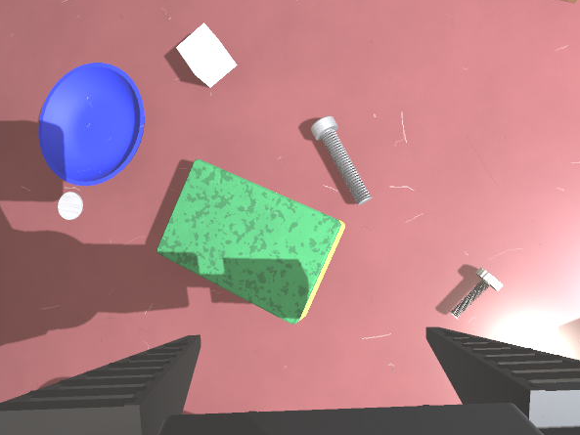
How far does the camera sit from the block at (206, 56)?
It's roughly 0.258 m from the lens.
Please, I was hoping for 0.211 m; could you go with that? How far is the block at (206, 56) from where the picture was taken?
About 0.258 m from the camera.
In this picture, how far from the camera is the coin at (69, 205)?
Roughly 0.303 m from the viewpoint.
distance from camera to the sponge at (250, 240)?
It's about 0.241 m away.
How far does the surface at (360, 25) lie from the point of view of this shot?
About 0.259 m from the camera.
